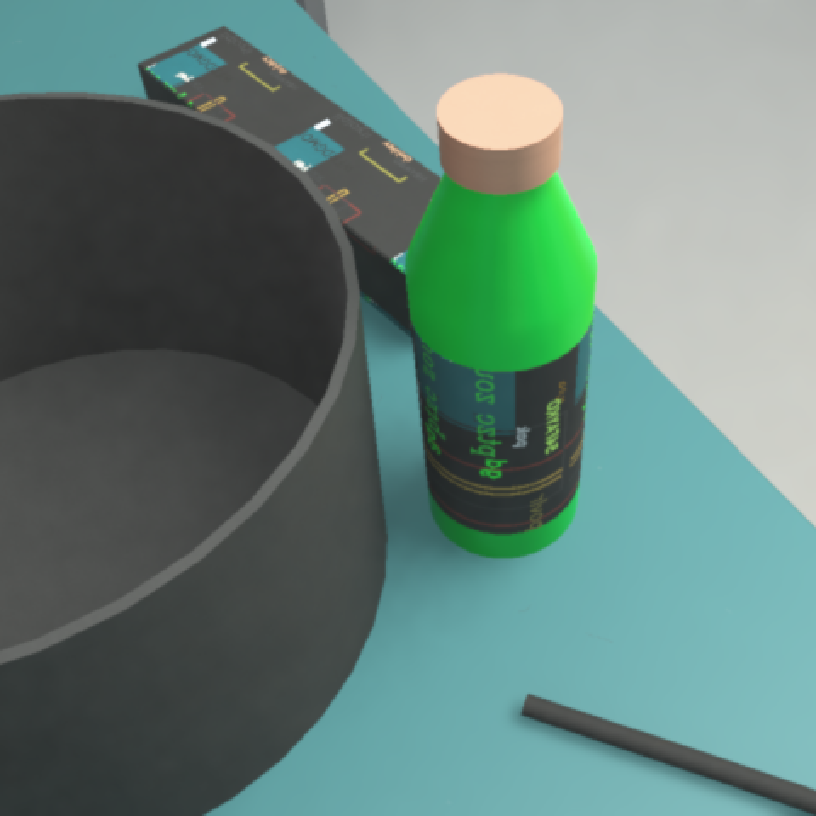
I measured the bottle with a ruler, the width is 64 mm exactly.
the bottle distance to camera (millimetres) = 359
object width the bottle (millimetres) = 64
